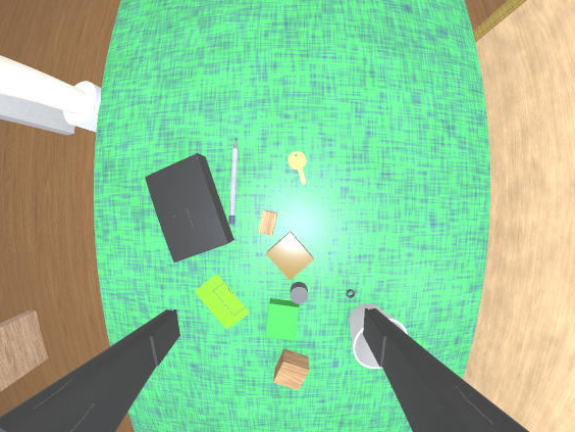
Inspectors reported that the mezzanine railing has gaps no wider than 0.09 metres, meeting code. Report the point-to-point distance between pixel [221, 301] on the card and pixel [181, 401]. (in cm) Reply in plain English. They're about 25.6 centimeters apart.
